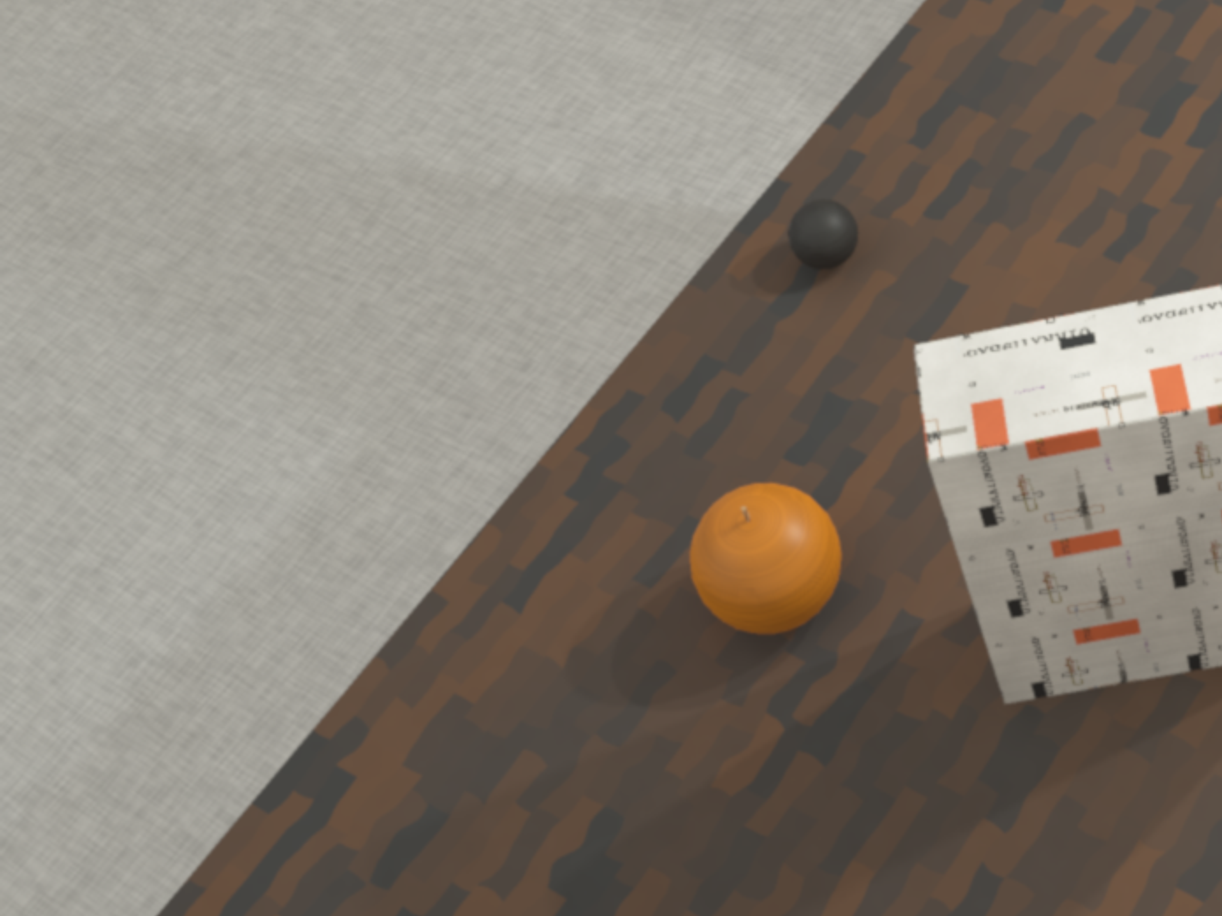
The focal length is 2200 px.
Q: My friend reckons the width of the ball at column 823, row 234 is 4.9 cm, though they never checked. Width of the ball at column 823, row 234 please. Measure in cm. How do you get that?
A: Depth ≈ 123.1 cm
Edges: (788, 233), (857, 233)
Span in pixels = 857 − 788 = 69 px
Physical span = depth × span in pixels / focal length = 123.1 × 69 / 2200 = 3.9 cm
